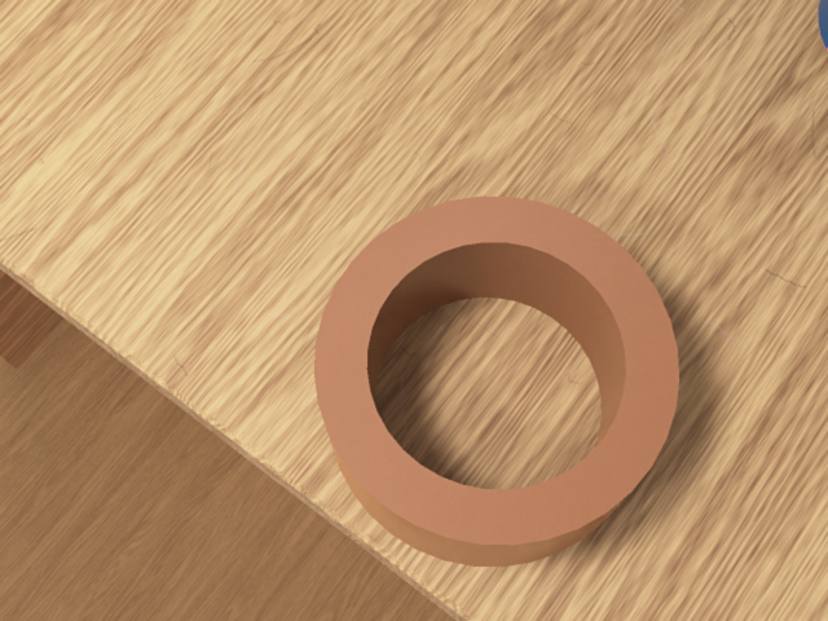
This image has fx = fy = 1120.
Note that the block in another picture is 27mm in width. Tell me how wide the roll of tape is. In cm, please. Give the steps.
Depth ~ 33.9 cm
Edge pixels: (363, 504), (621, 247)
Size in pixels = sqrt((621 - 363)**2 + (504 - 247)**2) = 364 px
Physical size = depth * size in pixels / focal length = 33.9 * 364 / 1120 = 11.0 cm
